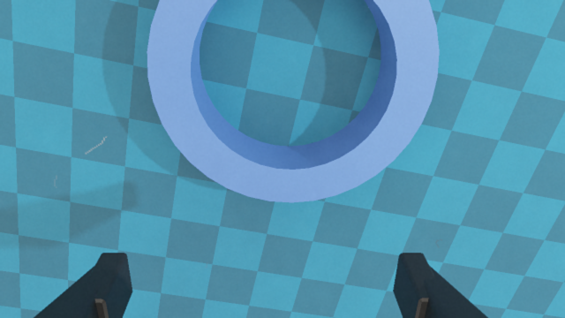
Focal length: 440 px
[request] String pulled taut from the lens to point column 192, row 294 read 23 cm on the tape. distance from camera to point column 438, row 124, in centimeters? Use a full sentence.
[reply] The camera sees point column 438, row 124 at a depth of 19.5 cm.
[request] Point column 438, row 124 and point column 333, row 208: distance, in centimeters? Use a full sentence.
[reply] The Euclidean distance from point column 438, row 124 to point column 333, row 208 measures 6.2 cm.
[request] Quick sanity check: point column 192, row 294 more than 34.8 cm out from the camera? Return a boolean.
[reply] False
